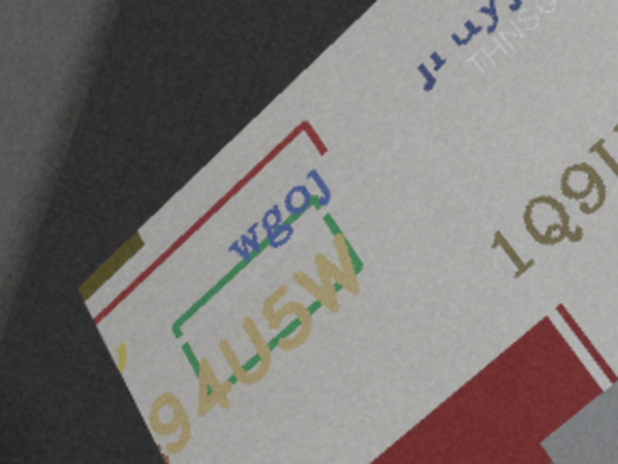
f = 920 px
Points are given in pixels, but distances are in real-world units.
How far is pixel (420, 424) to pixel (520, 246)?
3.6cm
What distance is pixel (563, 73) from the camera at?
16cm
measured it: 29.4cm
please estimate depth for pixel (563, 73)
29.4cm
